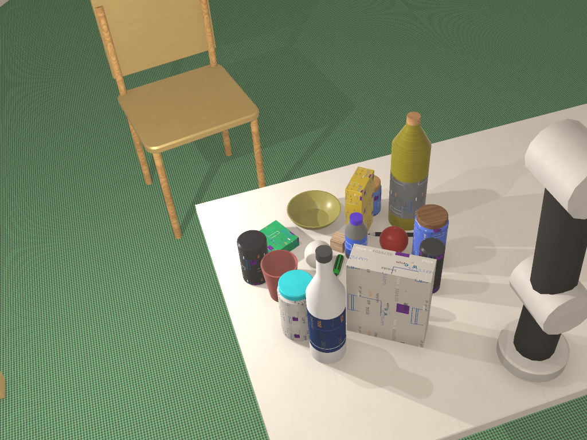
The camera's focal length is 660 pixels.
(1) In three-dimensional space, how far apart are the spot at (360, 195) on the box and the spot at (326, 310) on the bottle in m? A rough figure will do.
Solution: The 3D distance between the spot at (360, 195) on the box and the spot at (326, 310) on the bottle comes to 0.3 m.
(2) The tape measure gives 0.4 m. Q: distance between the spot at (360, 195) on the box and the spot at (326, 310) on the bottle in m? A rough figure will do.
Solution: Between the spot at (360, 195) on the box and the spot at (326, 310) on the bottle, the distance is 0.4 m.
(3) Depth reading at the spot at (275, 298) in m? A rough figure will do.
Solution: In camera coordinates, the spot at (275, 298) has a depth of 1.7 m.
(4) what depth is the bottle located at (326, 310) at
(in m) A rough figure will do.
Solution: The depth of the bottle located at (326, 310) is 1.4 m.
